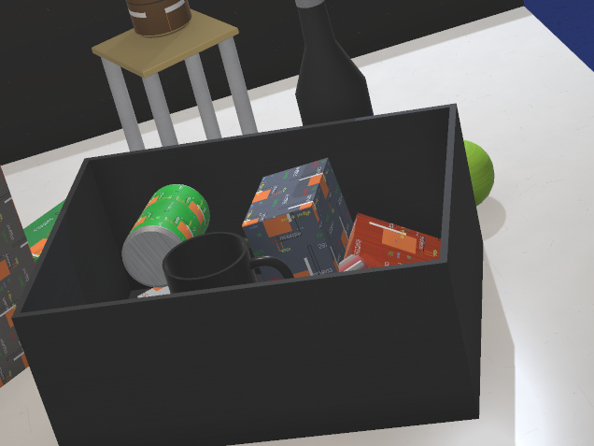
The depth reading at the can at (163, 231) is 1.57 m.
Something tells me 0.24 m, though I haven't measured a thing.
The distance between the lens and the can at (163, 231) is 1.57 m.
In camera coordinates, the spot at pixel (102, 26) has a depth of 2.14 m.
